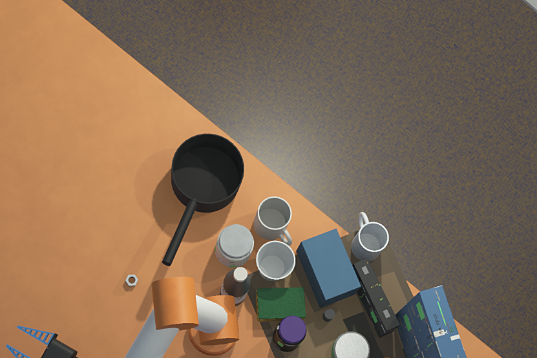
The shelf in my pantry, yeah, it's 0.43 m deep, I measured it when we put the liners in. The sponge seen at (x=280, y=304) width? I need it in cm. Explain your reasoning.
Depth: about 325.9 cm
Endpoints: (280, 287), (281, 319)
Span in the image = sqrt((281 - 280)^2 + (319 - 287)^2) = 32 px
Focal length: about 1410 px
Actual span = depth * span in the image / focal length = 325.9 * 32 / 1410 = 7.4 cm
